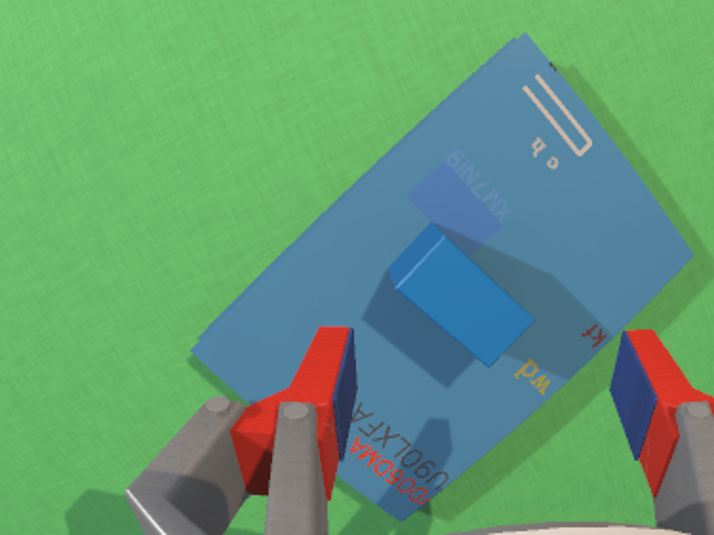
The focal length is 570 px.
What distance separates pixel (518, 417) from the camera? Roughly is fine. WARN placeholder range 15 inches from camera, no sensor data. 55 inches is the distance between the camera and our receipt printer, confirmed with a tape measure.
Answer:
Around 9 inches
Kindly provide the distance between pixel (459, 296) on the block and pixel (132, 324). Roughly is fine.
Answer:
Around 5 inches
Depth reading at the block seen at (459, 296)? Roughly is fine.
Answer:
Around 7 inches
